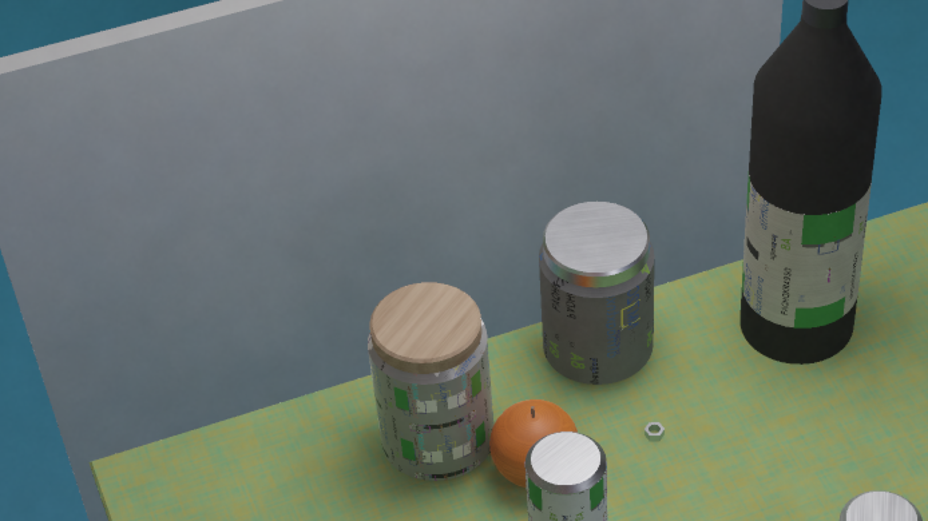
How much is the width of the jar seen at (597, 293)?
Roughly 0.08 meters.
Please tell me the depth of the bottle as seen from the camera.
Somewhere near 1.44 meters.
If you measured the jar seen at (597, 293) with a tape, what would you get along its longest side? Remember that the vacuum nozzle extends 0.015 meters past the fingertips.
0.14 meters end to end.
